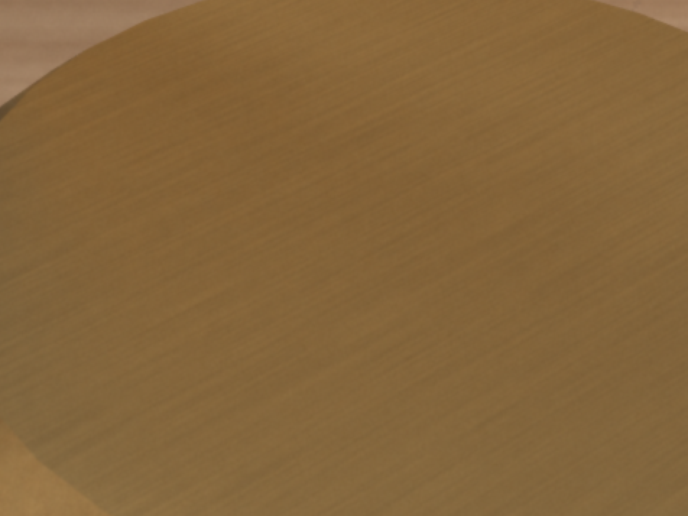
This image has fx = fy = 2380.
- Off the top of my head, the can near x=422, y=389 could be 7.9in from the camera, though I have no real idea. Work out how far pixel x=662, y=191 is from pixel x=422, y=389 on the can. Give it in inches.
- ~1.3in
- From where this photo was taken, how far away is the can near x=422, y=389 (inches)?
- Around 6.8in.
